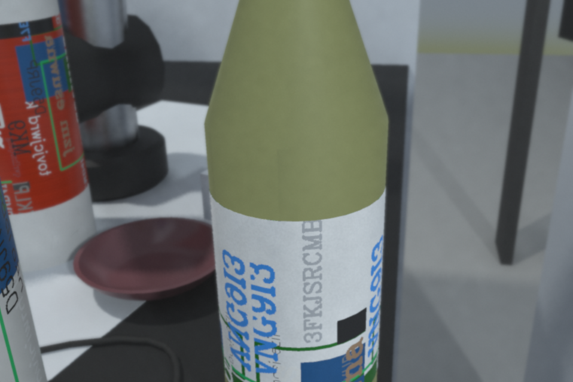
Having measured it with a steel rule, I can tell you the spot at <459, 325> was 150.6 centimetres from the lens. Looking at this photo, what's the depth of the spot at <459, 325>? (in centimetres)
150.6

